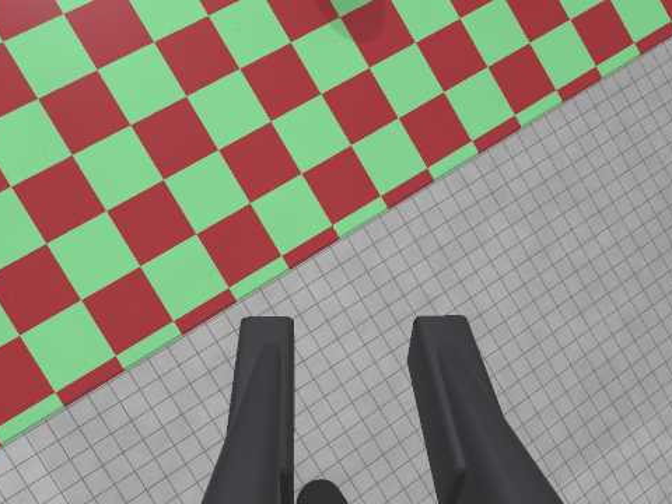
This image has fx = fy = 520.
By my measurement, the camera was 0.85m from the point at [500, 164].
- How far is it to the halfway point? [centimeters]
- 42.5 centimetres.
